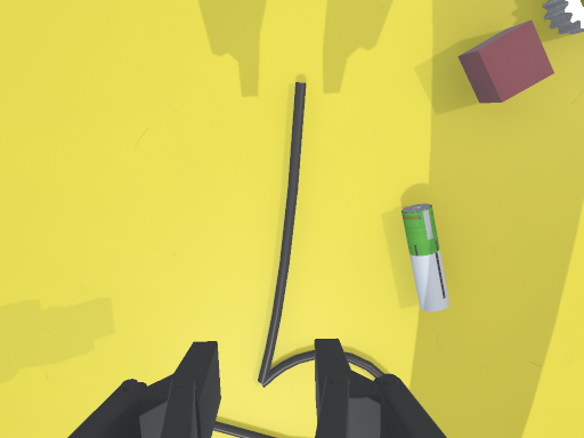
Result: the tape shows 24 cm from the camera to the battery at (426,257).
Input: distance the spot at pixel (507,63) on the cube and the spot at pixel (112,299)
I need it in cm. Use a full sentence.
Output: The distance from the spot at pixel (507,63) on the cube to the spot at pixel (112,299) is 22.6 cm.
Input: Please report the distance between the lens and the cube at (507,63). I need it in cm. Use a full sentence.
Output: Along the camera's viewing axis, the cube at (507,63) is 21 cm out.
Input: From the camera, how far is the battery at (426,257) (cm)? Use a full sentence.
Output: Along the camera's viewing axis, the battery at (426,257) is 24 cm out.
